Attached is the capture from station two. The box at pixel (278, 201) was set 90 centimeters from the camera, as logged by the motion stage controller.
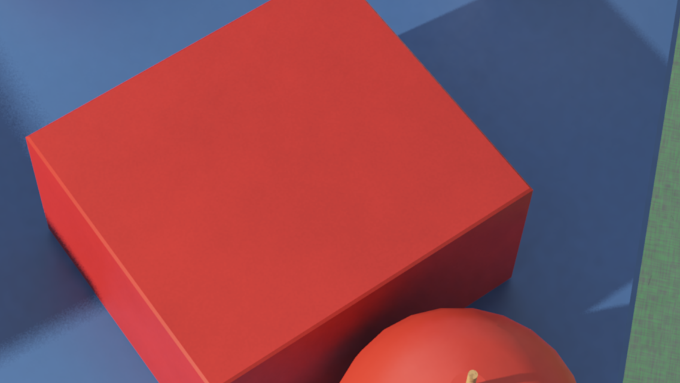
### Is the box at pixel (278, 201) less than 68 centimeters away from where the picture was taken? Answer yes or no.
no

